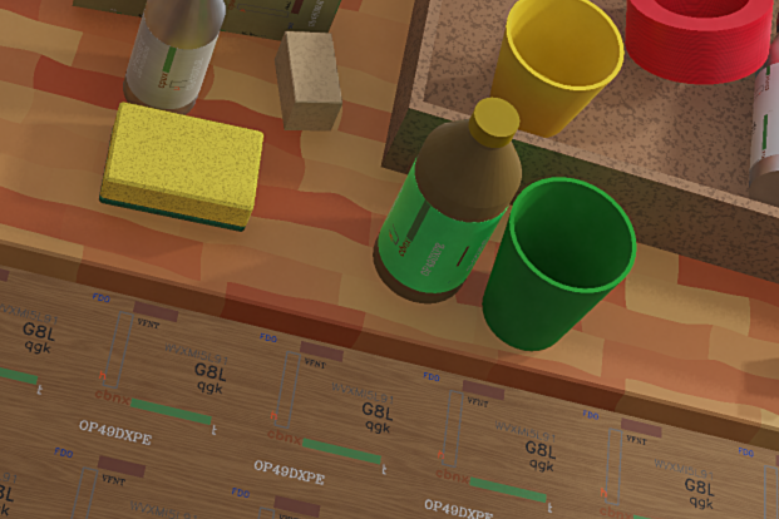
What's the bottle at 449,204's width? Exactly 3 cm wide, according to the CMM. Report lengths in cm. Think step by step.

Real size ≈ 3.0 cm (from the question)
Answer: 3.0 cm
